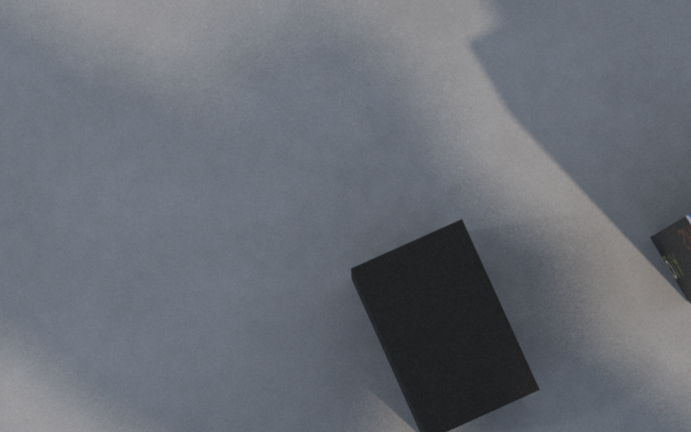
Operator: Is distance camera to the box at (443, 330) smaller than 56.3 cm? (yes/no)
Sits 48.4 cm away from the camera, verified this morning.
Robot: yes
